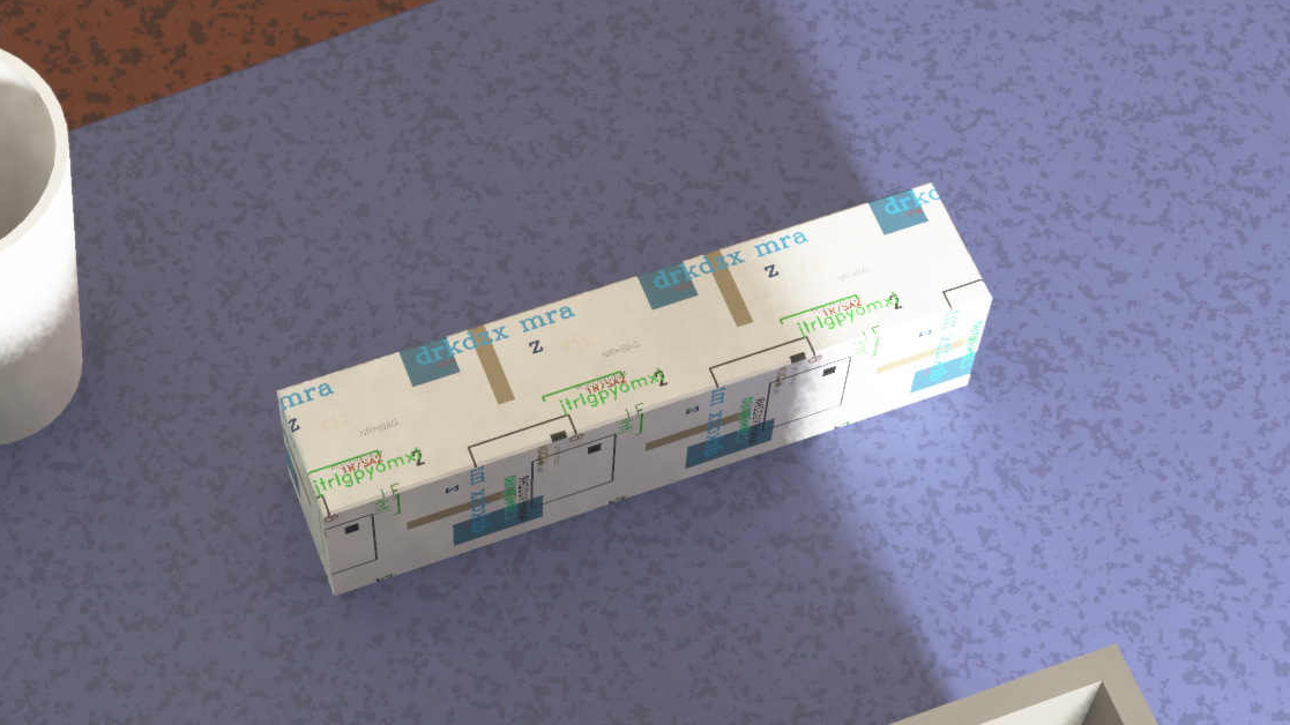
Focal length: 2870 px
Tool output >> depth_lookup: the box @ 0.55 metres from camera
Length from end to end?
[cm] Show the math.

Depth = 55.0 cm (your figure)
Edge pixels: (296, 496), (976, 270)
Span in pixels = sqrt((976 - 296)**2 + (496 - 270)**2) = 717 px
True span = depth * span in pixels / focal length = 55.0 * 717 / 2870 = 13.7 cm
